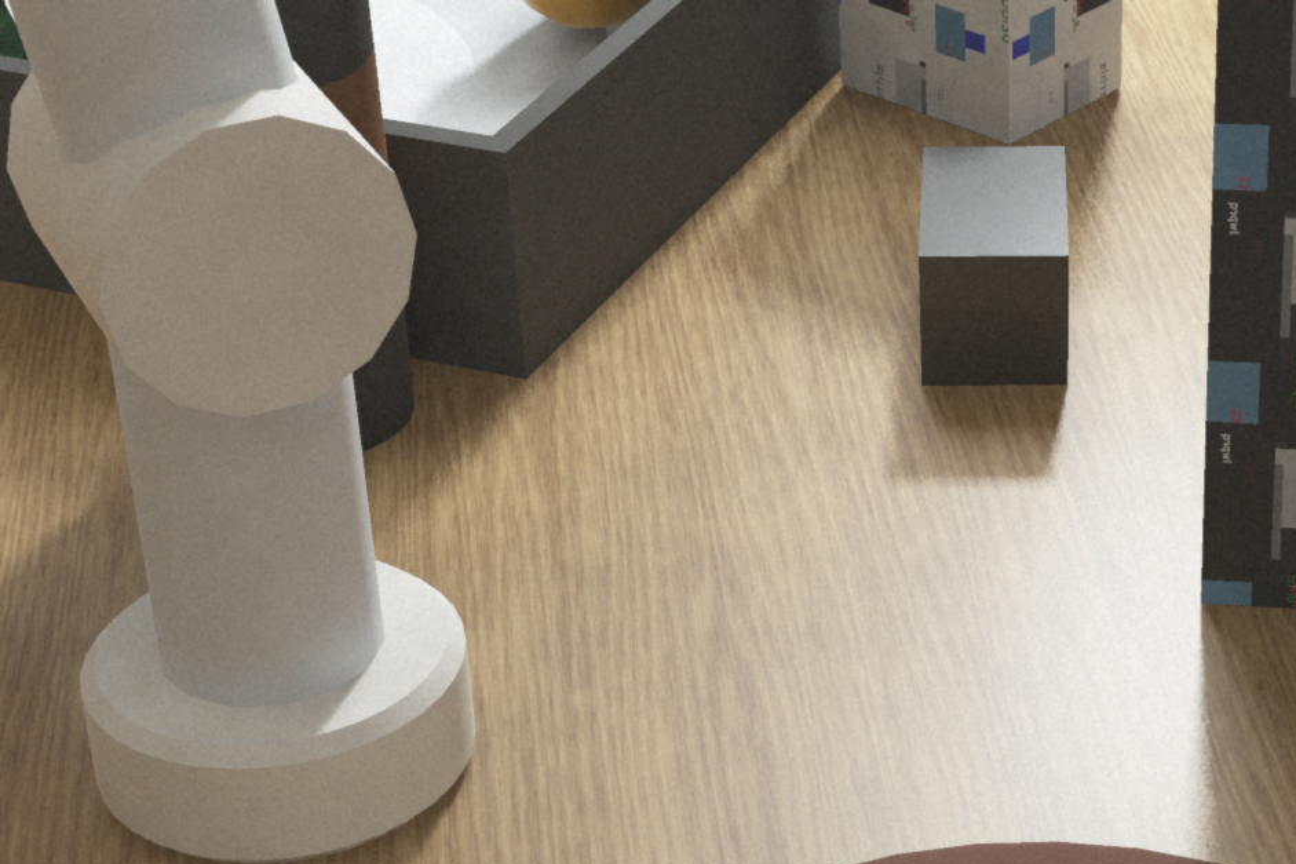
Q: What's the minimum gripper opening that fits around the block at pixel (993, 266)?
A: 0.044 metres
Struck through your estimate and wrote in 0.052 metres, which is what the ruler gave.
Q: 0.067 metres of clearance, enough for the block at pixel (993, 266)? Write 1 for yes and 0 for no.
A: 1
